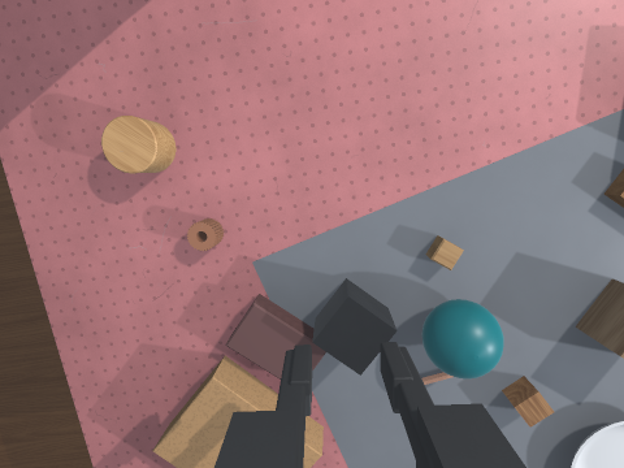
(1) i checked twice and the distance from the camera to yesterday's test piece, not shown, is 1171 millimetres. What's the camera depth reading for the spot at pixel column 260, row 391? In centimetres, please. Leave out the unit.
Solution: 30.5
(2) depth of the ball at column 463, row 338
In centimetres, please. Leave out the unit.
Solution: 24.4
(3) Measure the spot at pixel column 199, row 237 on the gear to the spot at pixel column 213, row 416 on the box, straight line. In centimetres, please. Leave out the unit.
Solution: 14.1
